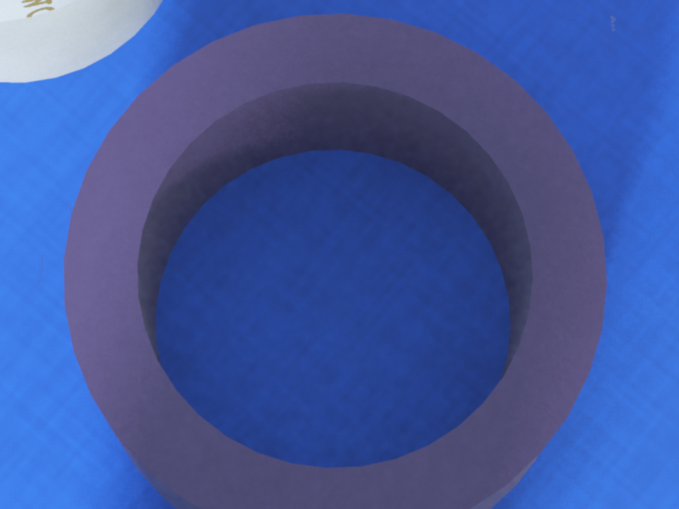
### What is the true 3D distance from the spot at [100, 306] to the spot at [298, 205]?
6.9 centimeters

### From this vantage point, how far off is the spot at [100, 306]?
40.7 centimeters

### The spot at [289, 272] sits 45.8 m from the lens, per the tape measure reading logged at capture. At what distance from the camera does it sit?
I think there's been a mix-up: it looks like 45.8 centimeters, not 45.8 m.

